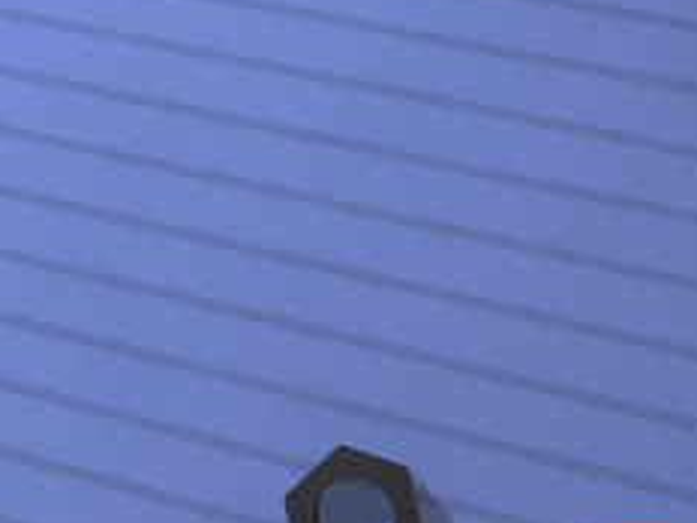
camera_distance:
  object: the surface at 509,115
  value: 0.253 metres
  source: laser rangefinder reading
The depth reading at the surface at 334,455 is 0.222 metres.
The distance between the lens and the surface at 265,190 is 0.252 metres.
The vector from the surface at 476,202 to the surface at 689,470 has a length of 0.089 metres.
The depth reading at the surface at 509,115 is 0.253 metres.
